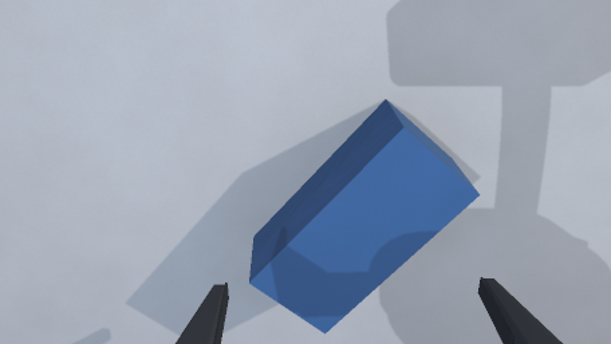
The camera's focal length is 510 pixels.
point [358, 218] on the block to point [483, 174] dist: 6.8 cm
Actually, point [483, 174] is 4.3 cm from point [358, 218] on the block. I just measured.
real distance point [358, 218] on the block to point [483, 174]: 4.3 cm
